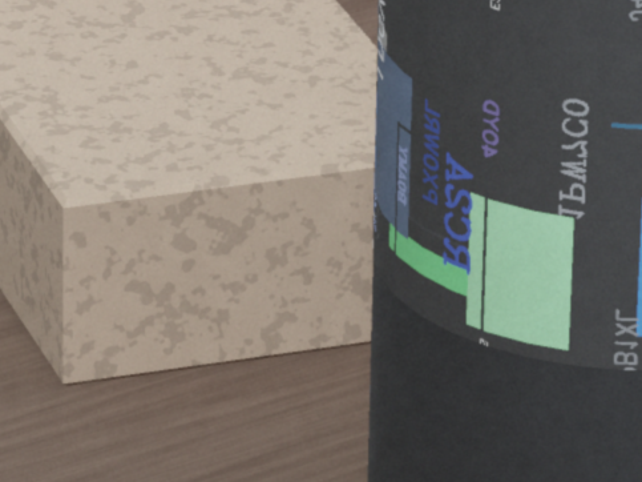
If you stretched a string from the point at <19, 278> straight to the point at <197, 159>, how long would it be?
approx. 3.1 cm
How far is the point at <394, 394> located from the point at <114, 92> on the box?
approx. 9.3 cm
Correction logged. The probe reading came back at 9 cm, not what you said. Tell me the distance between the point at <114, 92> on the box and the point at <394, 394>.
9 cm
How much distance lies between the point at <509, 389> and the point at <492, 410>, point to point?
approx. 0.4 cm
